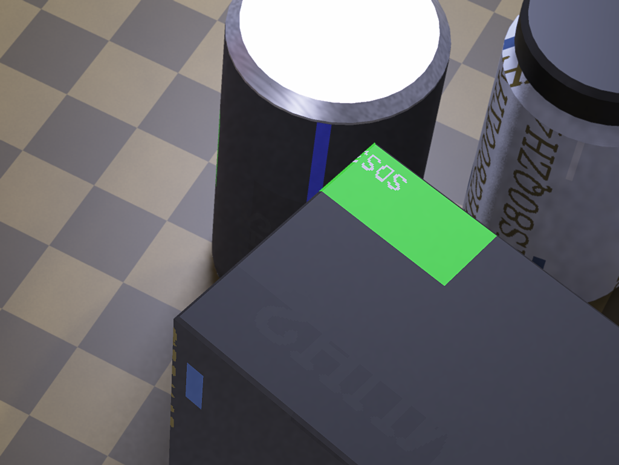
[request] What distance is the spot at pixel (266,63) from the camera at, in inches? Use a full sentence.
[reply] Measured from the camera, the spot at pixel (266,63) is 20.9 in away.
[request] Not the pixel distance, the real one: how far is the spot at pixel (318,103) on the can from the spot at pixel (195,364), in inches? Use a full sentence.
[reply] The direct distance between the spot at pixel (318,103) on the can and the spot at pixel (195,364) works out to 6.4 in.
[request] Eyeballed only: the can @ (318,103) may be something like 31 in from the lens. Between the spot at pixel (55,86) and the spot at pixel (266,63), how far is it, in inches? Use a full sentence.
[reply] From the spot at pixel (266,63) to the spot at pixel (55,86) it is 6.5 in.
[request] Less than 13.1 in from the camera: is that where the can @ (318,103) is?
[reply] no
